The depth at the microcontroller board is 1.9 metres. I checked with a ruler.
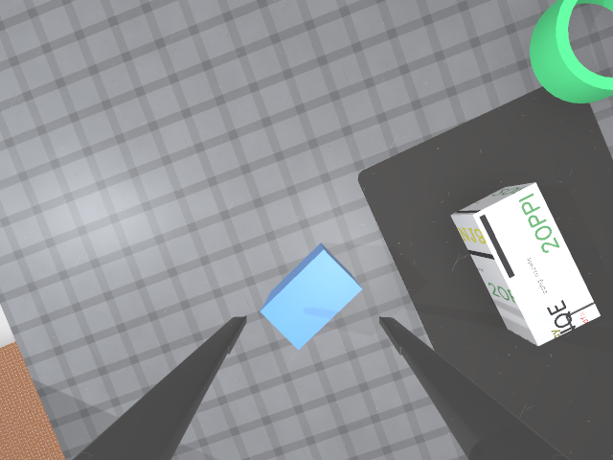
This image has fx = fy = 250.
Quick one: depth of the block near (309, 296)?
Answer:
In camera coordinates, the block near (309, 296) has a depth of 0.187 metres.
